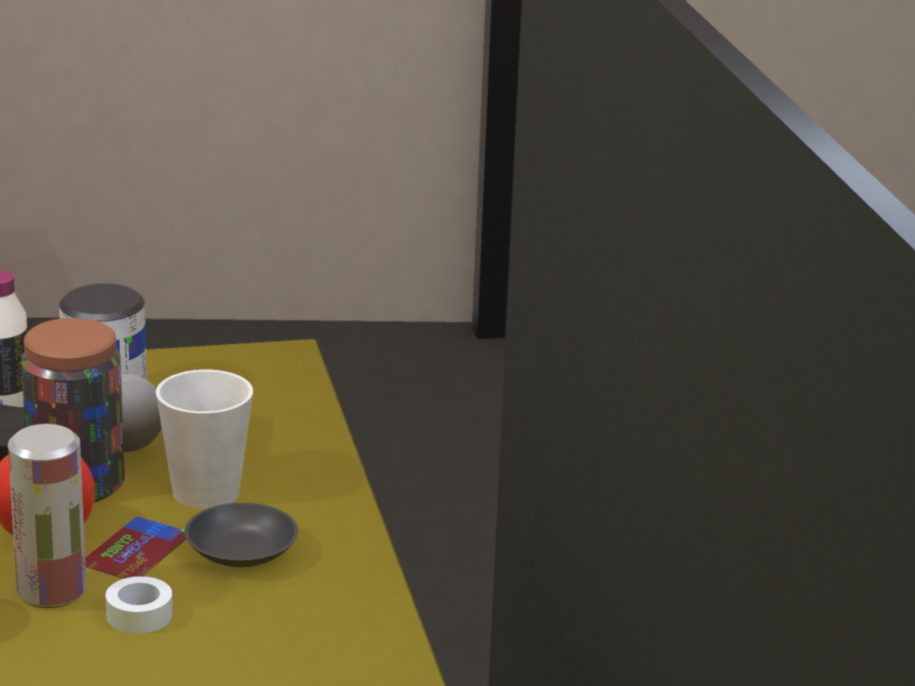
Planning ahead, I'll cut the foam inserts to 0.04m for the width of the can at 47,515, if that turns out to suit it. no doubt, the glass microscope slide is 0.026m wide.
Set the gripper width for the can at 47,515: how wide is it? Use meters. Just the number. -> 0.05
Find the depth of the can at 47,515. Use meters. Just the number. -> 1.65
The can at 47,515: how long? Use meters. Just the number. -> 0.14
